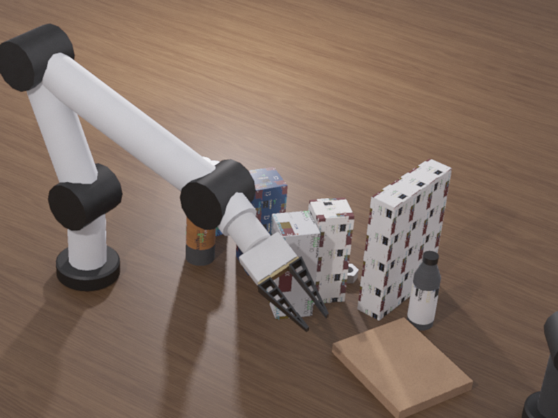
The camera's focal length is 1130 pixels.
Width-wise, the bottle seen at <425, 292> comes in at 0.05 meters.
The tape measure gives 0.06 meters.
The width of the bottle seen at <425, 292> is 0.06 meters.
